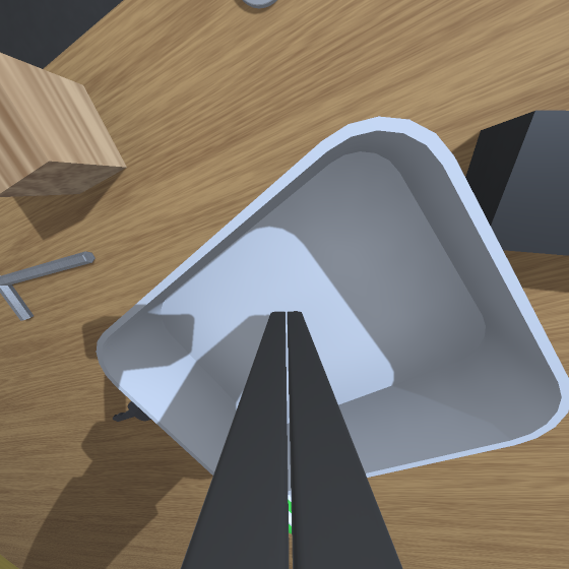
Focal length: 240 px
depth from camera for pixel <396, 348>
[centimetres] Maybe 12.6 cm.
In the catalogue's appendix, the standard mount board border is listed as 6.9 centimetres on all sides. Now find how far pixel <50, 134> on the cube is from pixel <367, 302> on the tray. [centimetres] Somewhere around 14.8 cm.
